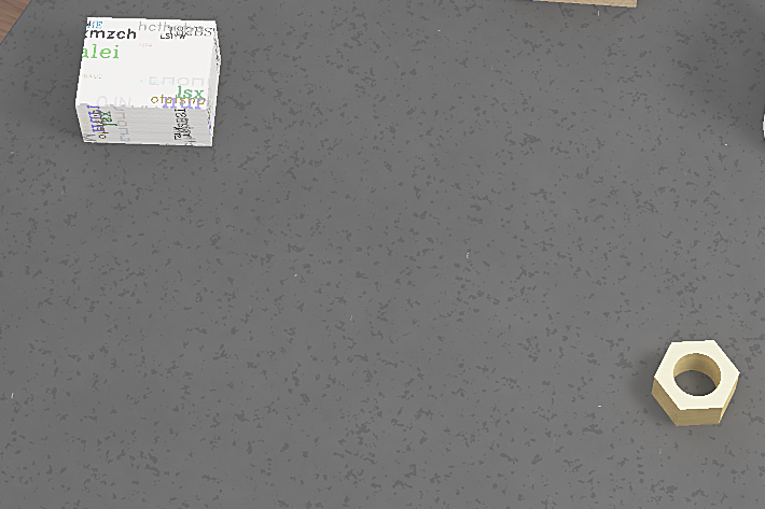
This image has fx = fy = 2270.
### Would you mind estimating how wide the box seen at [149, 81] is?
76 mm

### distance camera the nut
1194 mm

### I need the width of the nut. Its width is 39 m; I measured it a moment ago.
Roughly 39 mm. The 39 m figure must have the wrong number or unit.

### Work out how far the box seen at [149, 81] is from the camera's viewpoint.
1253 mm

